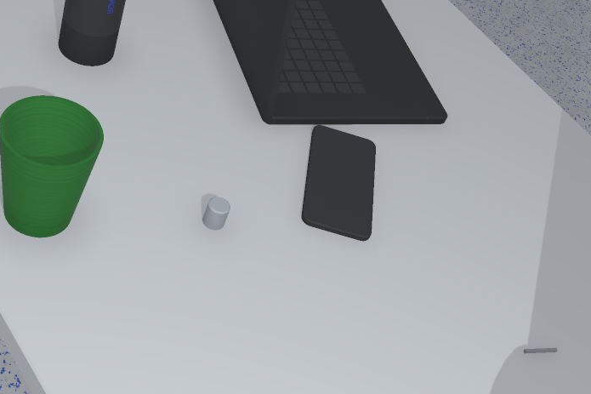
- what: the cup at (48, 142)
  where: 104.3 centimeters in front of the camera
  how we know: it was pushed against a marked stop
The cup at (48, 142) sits 104.3 centimeters from the camera.
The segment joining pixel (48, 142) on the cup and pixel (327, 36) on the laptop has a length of 53.7 centimeters.
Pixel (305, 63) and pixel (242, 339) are 49 centimeters apart.
